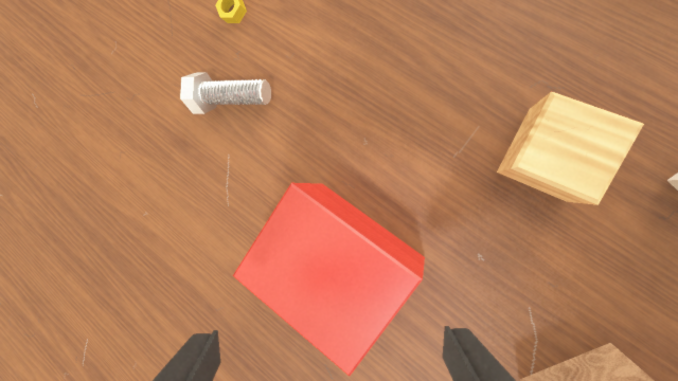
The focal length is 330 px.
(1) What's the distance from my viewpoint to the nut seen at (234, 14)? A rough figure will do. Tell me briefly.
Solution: 17 centimetres.
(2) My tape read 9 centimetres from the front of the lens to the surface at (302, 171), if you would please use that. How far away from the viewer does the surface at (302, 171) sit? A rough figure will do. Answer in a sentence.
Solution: It's 9 centimetres.
